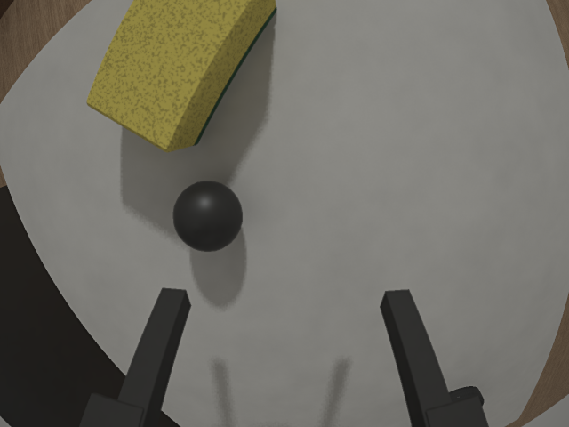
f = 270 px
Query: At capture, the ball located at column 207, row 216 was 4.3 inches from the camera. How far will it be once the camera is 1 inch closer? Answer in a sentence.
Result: Going by the figure you gave, it's 3.3 inches.
